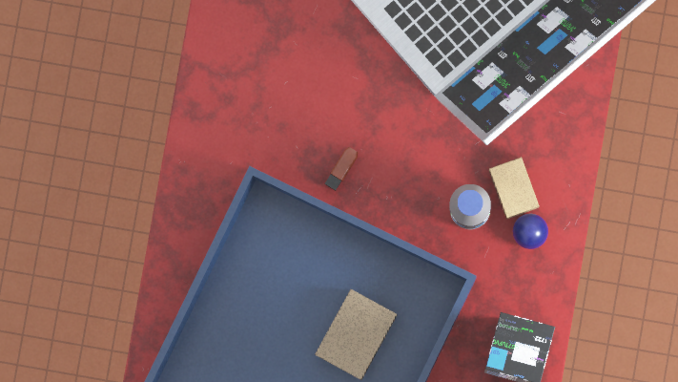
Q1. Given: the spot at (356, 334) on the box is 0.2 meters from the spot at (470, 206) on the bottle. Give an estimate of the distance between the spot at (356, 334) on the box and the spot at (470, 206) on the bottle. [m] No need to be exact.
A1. 0.2 meters.

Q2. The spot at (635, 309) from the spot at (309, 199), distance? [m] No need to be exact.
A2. 0.8 meters.

